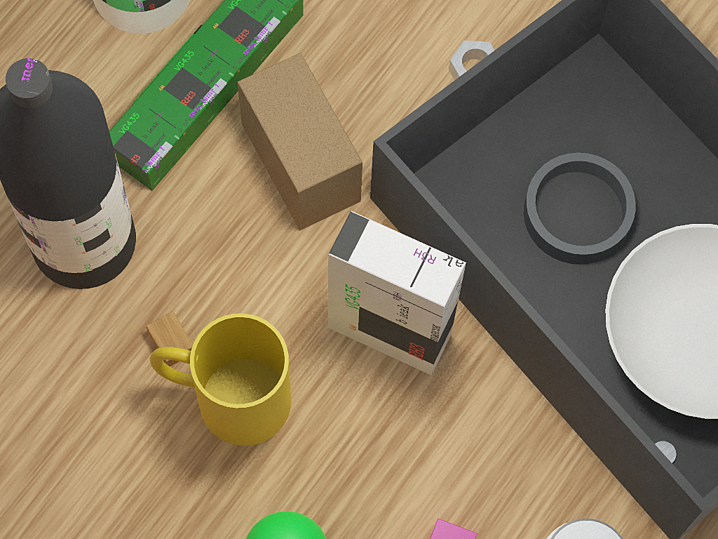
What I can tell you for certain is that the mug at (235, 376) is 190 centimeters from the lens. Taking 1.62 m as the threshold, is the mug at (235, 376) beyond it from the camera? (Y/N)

Y.

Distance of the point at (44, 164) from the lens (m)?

1.65 m.

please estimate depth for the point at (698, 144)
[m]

2 m.

